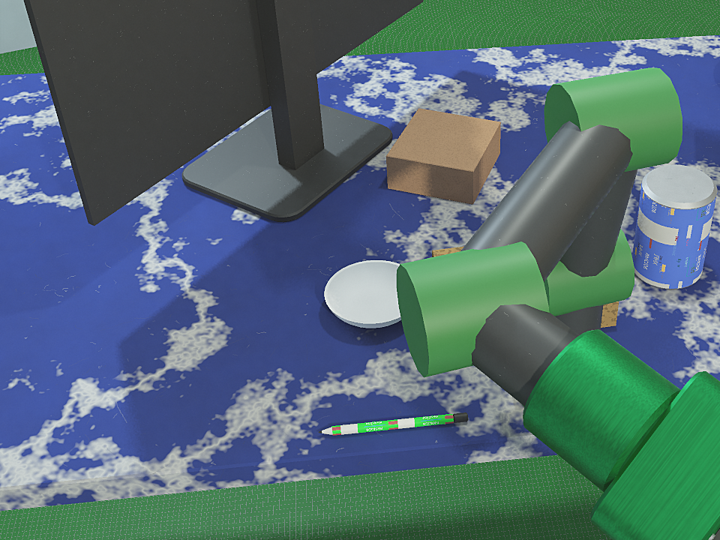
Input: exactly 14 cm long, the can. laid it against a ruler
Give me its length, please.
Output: 14 cm
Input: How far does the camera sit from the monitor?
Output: 118 cm
